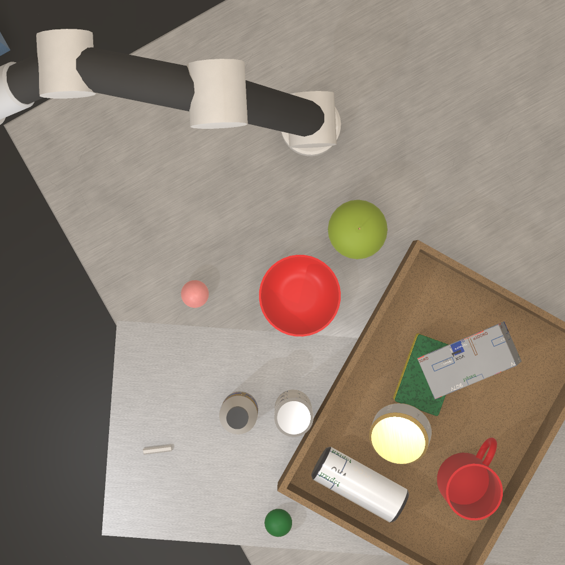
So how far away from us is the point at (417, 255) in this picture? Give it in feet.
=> 6.5ft.
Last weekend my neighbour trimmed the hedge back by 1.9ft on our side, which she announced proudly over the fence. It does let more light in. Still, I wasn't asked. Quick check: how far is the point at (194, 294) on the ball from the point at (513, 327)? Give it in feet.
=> 1.5ft.
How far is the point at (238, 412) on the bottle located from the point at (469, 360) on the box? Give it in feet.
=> 1.1ft.
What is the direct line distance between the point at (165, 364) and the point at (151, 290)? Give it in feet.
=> 0.4ft.
